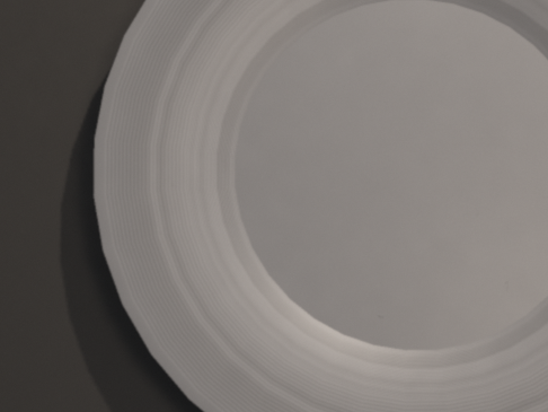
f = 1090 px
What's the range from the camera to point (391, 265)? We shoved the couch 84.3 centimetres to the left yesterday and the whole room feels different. About 33.5 centimetres
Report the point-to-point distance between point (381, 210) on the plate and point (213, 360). About 7 centimetres
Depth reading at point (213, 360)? About 32.1 centimetres
